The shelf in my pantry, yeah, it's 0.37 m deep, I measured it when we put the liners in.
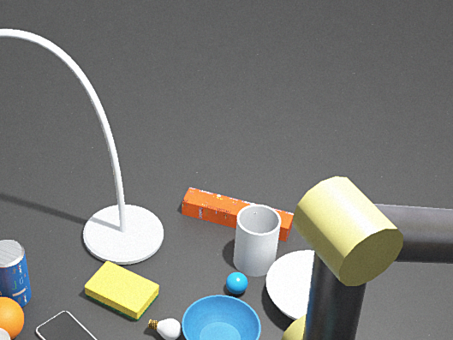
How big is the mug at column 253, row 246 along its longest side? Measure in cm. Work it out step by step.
Depth ≈ 150.9 cm
Endpoints: (251, 275), (261, 204)
Size in pixels = √((261 - 251)² + (275 - 204)²) = 72 px
Focal length ≈ 810 px
Physical size = depth × size in pixels / focal length = 150.9 × 72 / 810 = 13.4 cm
